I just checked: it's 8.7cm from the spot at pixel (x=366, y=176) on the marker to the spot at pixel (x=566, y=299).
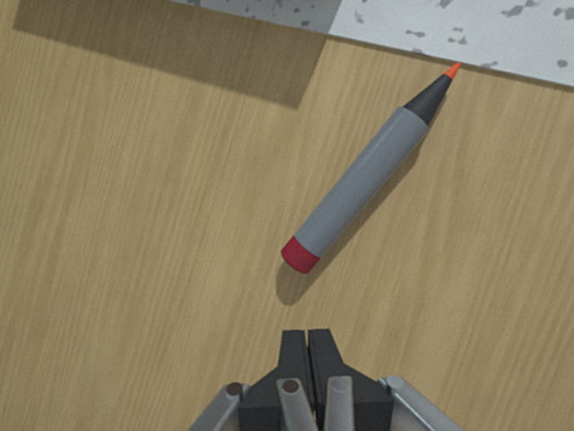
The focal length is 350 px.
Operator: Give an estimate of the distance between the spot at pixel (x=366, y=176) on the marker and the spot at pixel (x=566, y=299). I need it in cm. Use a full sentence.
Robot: The direct distance between the spot at pixel (x=366, y=176) on the marker and the spot at pixel (x=566, y=299) works out to 8.7cm.
